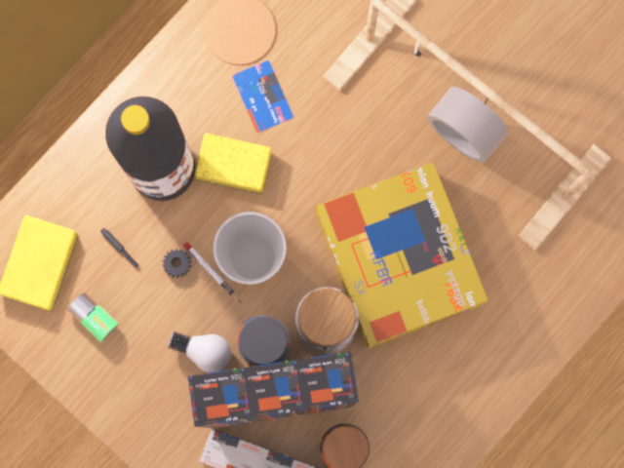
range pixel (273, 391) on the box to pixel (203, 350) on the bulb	28 centimetres
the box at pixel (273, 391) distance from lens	162 centimetres
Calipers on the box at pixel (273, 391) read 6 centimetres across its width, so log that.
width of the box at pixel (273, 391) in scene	6 centimetres
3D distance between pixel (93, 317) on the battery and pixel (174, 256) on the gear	13 centimetres
